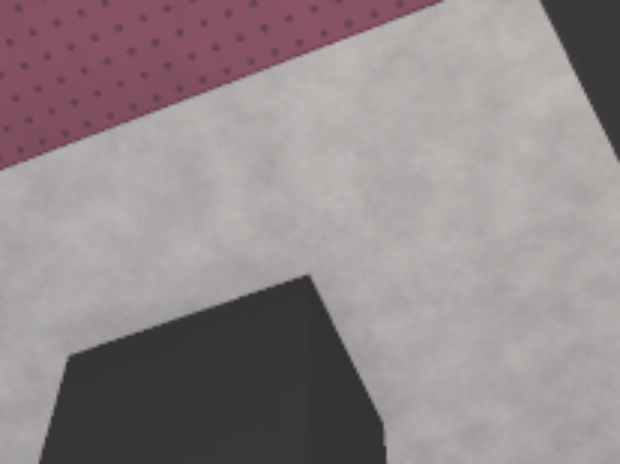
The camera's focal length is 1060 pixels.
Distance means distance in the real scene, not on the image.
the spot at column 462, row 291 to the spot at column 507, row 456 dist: 0.33 m
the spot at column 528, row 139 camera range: 1.32 m
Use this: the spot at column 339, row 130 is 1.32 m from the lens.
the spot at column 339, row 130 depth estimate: 1.32 m
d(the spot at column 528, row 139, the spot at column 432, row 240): 0.18 m
